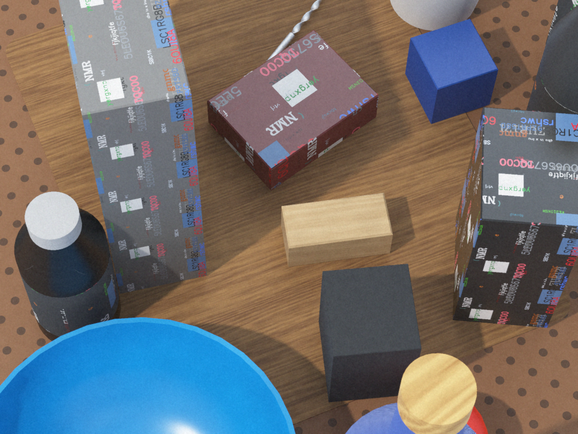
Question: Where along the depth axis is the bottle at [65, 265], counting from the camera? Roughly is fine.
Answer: 81 cm

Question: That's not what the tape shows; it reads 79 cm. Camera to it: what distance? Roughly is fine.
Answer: 79 cm

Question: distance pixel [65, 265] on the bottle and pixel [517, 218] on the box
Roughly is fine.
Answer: 25 cm

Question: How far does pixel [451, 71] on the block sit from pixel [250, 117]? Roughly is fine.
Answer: 13 cm

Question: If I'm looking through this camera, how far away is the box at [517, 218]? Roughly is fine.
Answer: 77 cm

